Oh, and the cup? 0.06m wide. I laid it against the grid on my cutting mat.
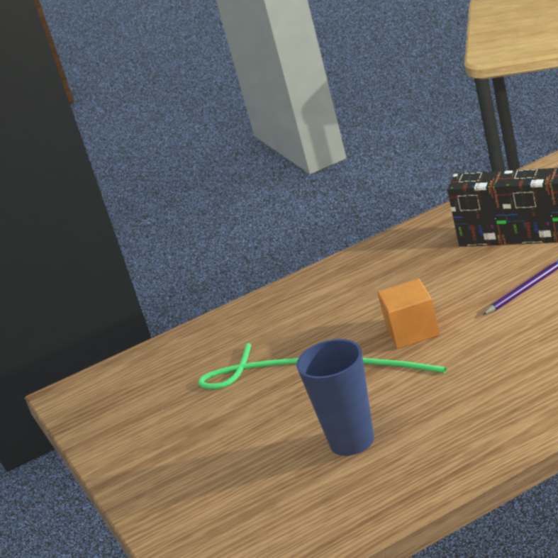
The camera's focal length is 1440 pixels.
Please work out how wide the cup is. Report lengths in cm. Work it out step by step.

True size ~ 6.0 cm (given)
So the width is 6.0 cm.
